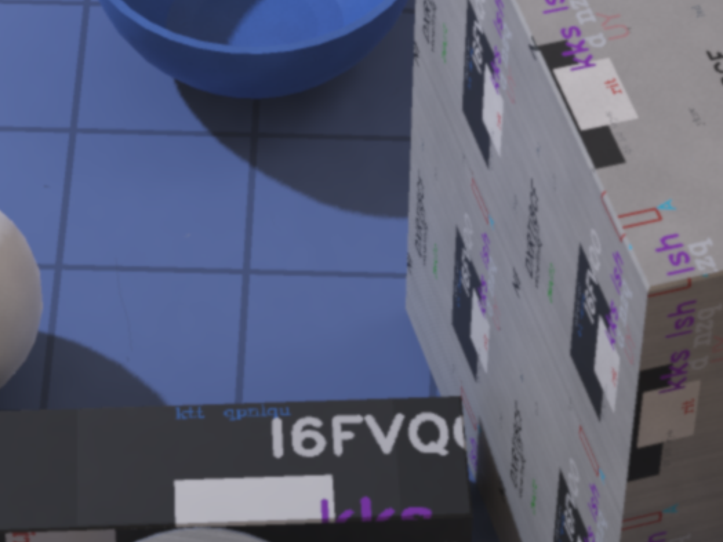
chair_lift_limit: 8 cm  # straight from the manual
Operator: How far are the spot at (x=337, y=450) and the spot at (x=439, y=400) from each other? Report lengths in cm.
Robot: Just about 3.4 cm.
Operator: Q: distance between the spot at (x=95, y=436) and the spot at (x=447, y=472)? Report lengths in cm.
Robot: Roughly 9.9 cm in a straight line.
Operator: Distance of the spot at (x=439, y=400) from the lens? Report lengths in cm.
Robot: Somewhere near 98.6 cm.
